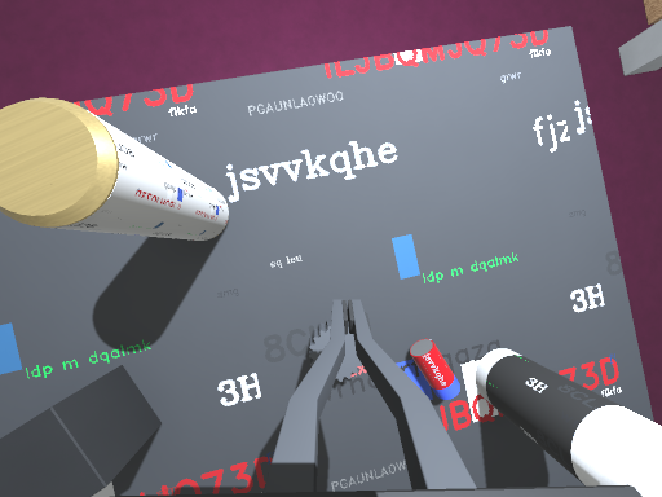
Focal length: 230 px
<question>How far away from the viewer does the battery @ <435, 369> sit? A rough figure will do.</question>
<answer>21 cm</answer>
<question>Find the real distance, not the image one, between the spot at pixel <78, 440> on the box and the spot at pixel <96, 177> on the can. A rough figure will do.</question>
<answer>20 cm</answer>
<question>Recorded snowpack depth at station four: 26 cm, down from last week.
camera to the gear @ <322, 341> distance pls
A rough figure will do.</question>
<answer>21 cm</answer>
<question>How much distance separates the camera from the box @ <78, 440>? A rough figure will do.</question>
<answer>16 cm</answer>
